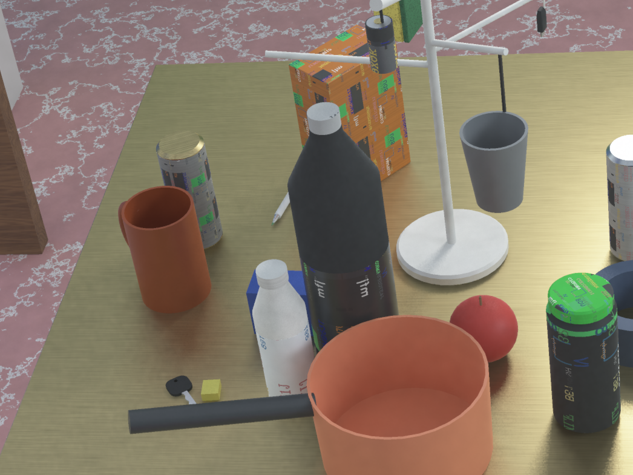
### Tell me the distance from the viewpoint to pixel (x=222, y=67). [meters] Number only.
2.3

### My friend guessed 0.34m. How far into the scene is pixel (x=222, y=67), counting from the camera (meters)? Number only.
2.3

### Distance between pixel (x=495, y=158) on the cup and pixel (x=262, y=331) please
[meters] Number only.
0.28

